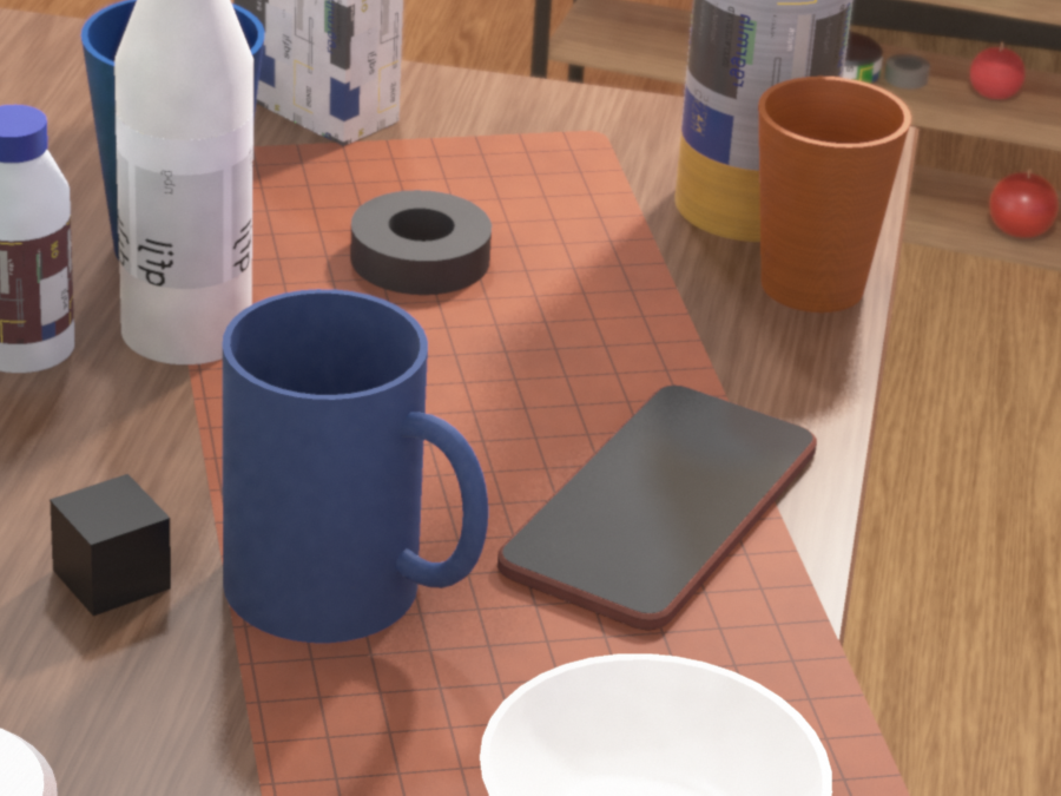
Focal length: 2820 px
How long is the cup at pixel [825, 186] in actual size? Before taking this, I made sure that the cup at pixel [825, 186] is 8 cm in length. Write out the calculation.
Actual span ≈ 8.0 cm (given)
Answer: 8.0 cm
